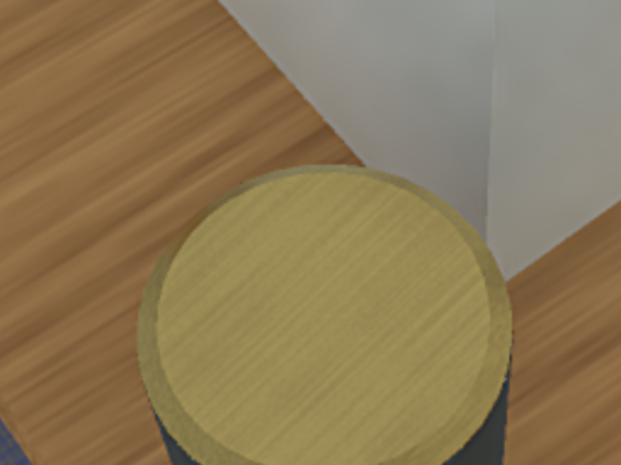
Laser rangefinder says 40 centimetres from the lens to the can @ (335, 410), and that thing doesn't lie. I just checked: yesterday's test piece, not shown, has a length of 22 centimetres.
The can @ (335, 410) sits 40 centimetres from the camera.
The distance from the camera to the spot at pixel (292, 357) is 40.6 centimetres.
